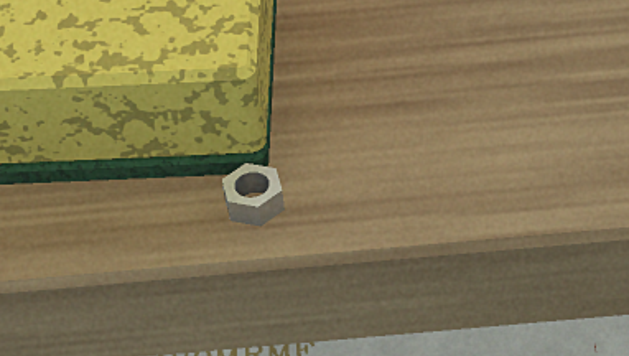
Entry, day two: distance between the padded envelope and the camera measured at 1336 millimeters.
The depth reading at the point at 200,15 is 537 millimeters.
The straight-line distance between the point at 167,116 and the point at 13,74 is 36 millimeters.
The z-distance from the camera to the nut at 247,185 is 539 millimeters.
